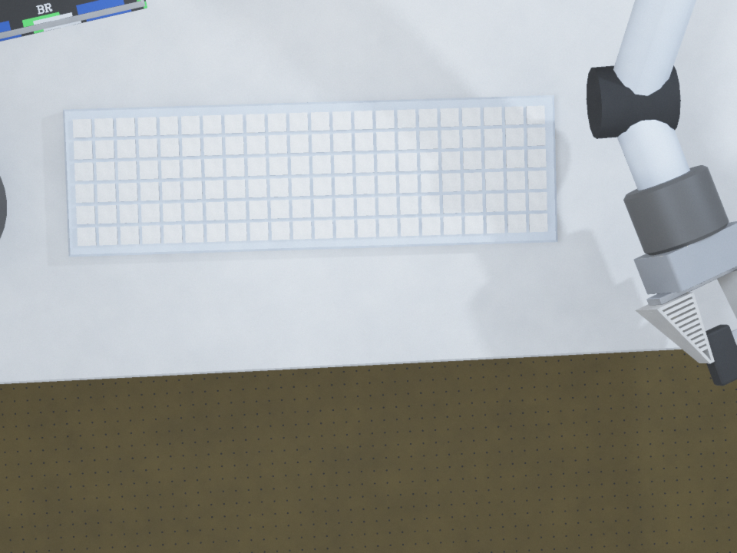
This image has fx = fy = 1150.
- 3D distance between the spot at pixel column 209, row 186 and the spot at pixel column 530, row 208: 0.283 m
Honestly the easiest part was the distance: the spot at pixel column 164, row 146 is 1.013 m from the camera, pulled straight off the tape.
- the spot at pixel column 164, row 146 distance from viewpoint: 1.013 m
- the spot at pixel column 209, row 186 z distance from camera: 1.015 m
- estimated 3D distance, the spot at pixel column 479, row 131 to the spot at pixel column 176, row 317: 0.317 m
